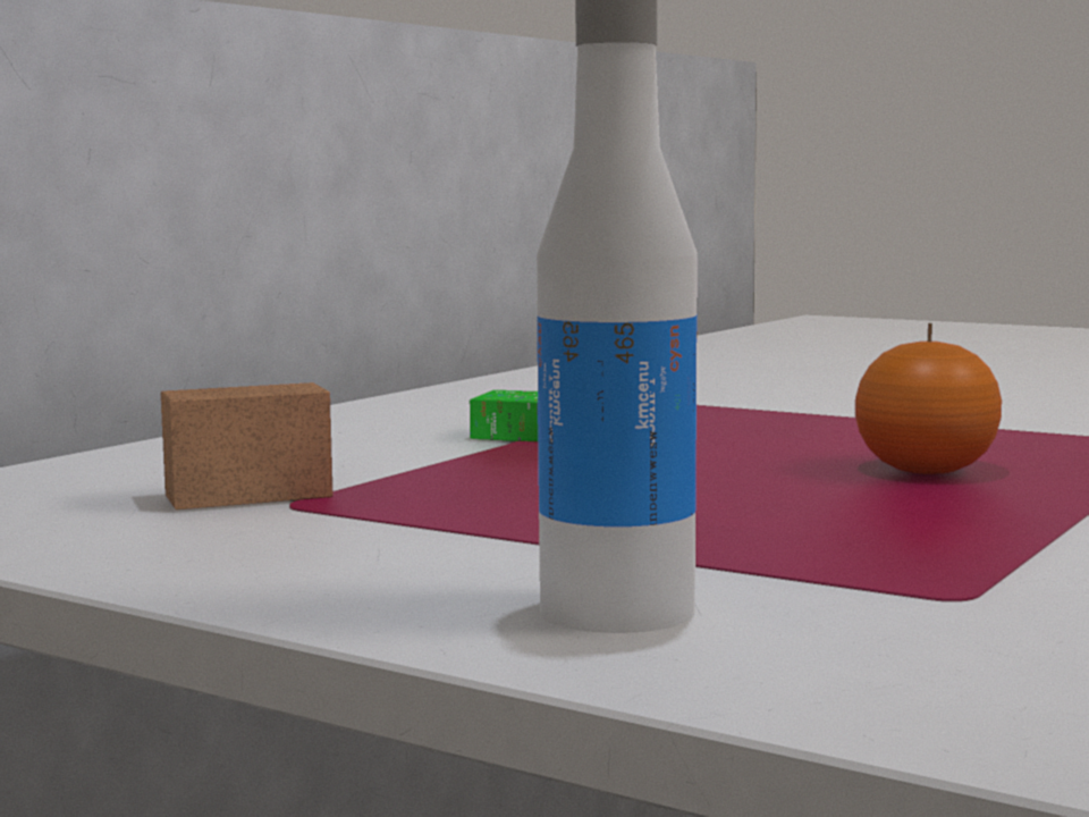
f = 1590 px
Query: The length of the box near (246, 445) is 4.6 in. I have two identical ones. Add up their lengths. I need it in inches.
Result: 9.2 in
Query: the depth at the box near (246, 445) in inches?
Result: 44.2 in
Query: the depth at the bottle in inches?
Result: 31.3 in
